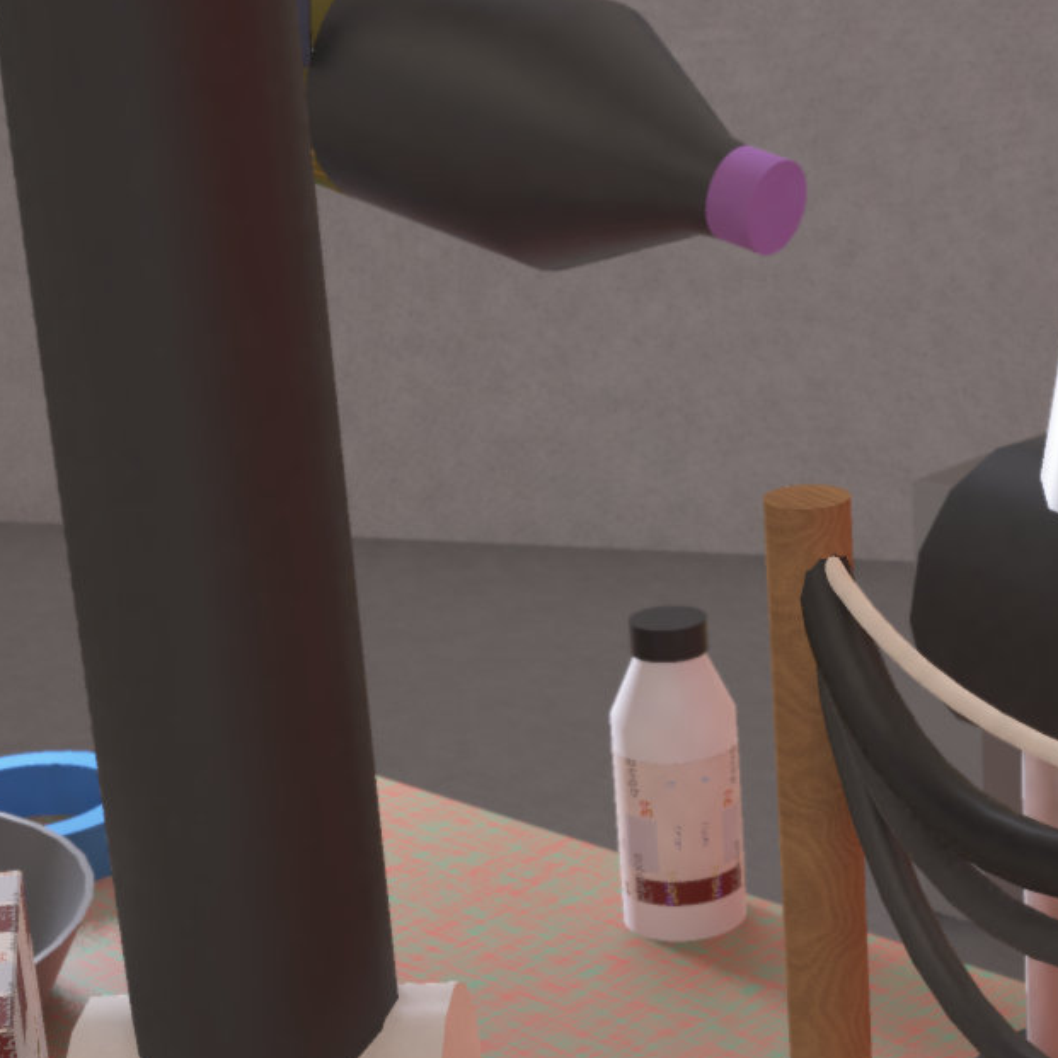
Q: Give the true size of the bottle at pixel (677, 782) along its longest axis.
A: 130 mm
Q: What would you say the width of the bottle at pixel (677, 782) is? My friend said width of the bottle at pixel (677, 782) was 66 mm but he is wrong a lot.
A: 47 mm
